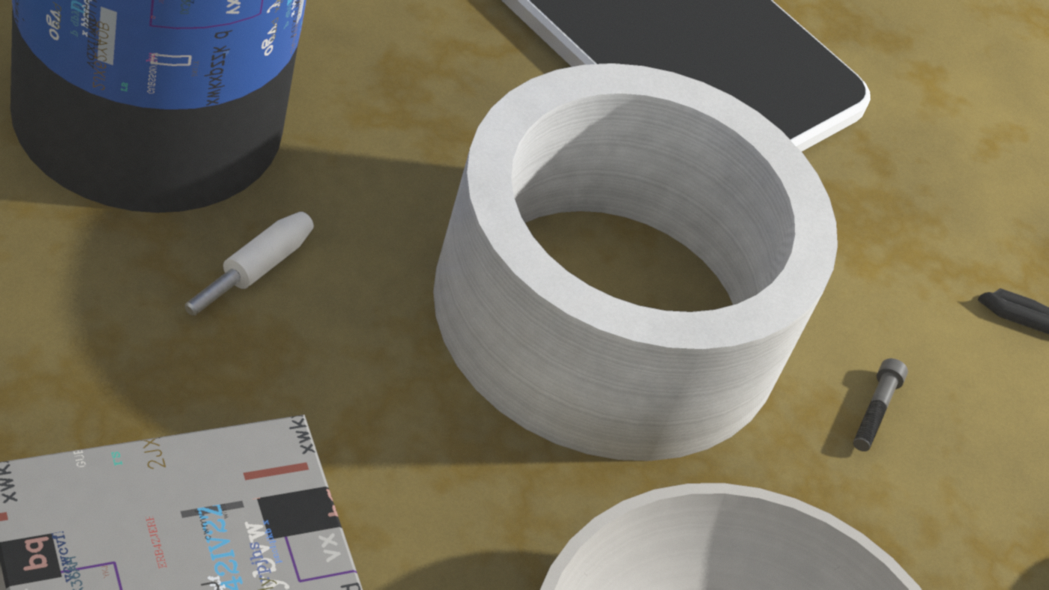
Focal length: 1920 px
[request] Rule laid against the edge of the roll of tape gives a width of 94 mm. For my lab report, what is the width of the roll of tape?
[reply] 94 mm
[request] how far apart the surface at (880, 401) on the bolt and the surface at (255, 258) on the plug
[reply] Approximately 173 mm
